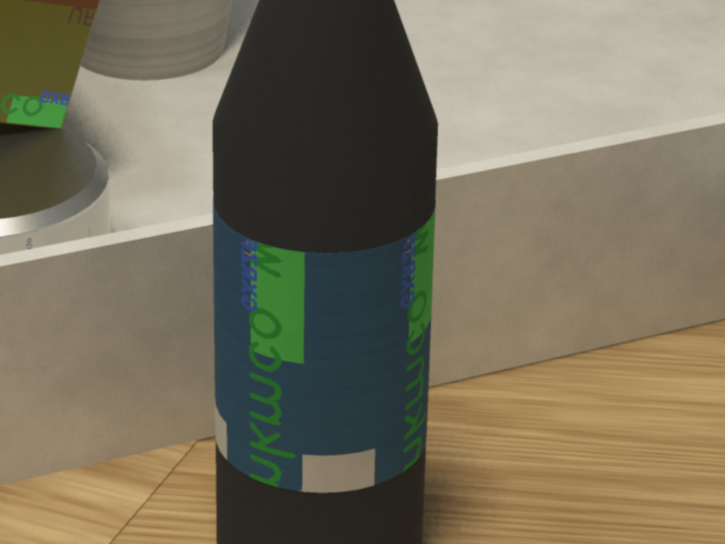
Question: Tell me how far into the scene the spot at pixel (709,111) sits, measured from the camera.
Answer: 0.993 metres.

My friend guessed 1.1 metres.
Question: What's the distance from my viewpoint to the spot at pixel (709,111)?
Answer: 0.993 metres.

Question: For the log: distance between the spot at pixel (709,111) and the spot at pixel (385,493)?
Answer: 0.338 metres.

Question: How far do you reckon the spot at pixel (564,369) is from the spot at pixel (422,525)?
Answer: 0.114 metres.

